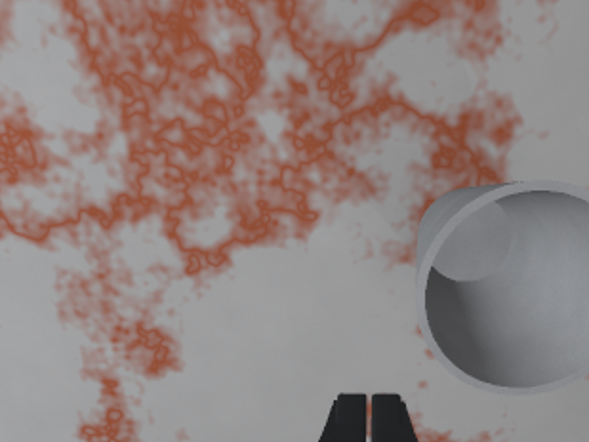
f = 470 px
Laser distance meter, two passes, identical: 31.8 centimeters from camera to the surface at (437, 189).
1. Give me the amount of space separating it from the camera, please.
31.8 centimeters.
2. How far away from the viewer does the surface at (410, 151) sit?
31.7 centimeters.
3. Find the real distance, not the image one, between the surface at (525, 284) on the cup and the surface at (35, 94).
33.6 centimeters.
